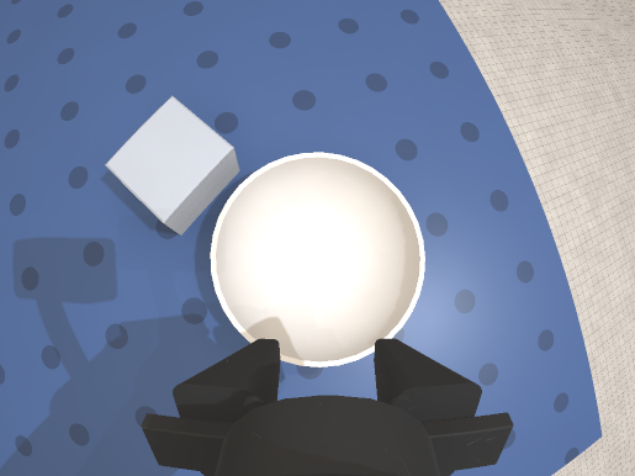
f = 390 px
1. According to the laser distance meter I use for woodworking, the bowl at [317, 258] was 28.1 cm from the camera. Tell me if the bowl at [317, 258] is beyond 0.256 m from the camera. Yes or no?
Yes.
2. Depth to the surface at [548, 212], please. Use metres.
1.15
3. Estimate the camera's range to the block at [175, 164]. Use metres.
0.234
